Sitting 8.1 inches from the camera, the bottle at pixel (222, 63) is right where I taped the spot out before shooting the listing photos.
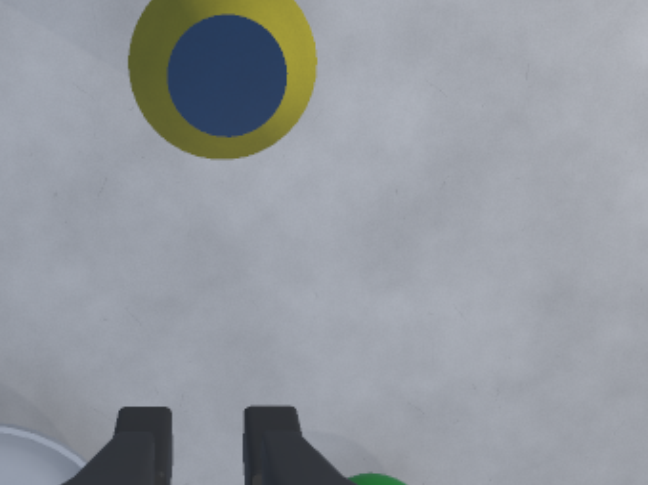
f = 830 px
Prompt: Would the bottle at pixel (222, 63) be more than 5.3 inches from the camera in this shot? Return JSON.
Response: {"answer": true}

